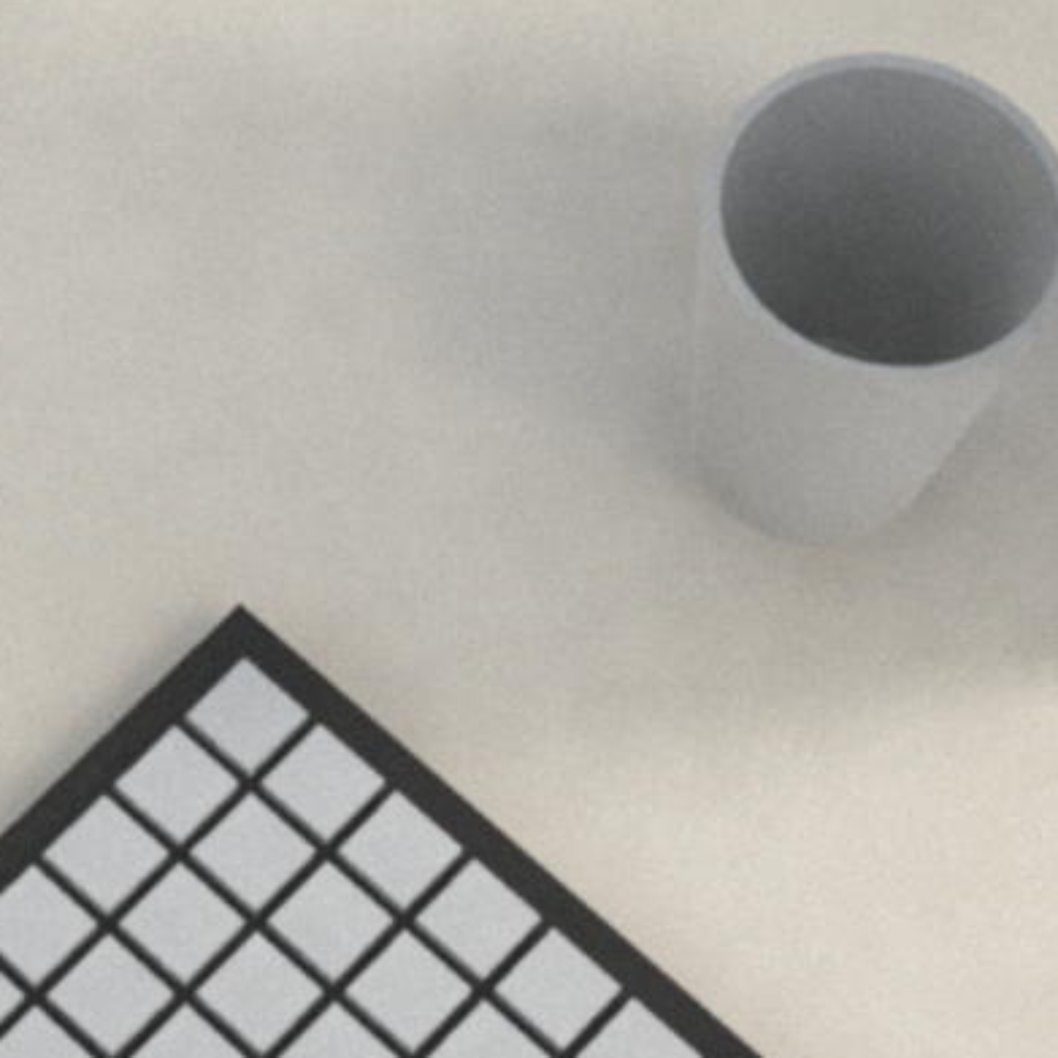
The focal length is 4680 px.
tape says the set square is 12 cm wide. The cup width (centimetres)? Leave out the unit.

6.3

